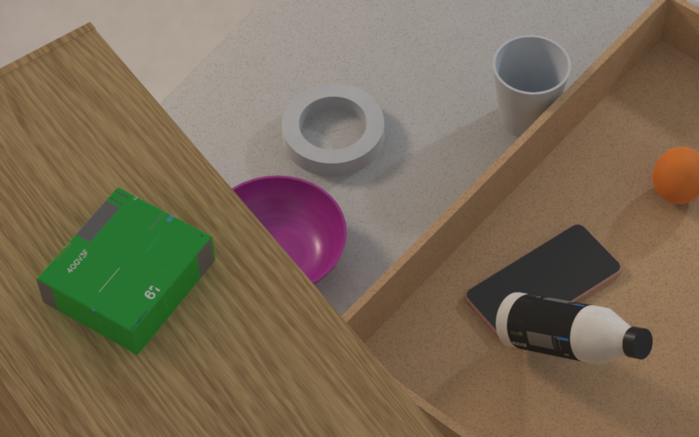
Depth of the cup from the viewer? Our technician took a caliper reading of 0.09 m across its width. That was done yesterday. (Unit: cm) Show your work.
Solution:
Physical span = 9.0 cm (given)
Opposite edges: (498, 103), (557, 43)
Apparent span = sqrt((557 - 498)^2 + (103 - 43)^2) = 84 px
Focal length ≈ 1750 px
Depth = focal length * physical span / apparent span = 1750 * 9.0 / 84 = 187.5 cm
